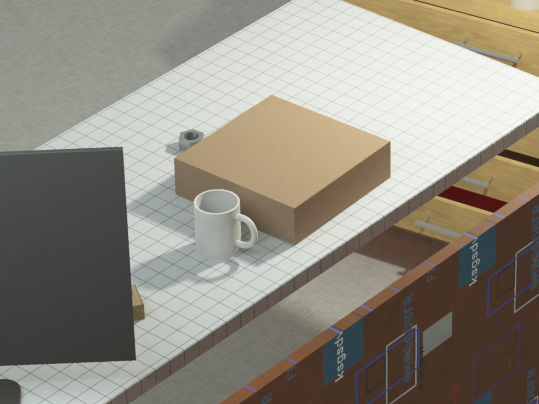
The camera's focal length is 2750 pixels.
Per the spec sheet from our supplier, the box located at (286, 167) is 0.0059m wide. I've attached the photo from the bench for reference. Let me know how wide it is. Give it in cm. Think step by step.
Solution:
0.0059m can't be right, so I'll go by the picture.
Distance ≈ 431.4 cm
Opposite edges: (203, 138), (358, 199)
Span in the image = √((358 − 203)² + (199 − 138)²) = 167 px
Physical span = distance × span in the image / focal length = 431.4 × 167 / 2750 = 26.2 cm
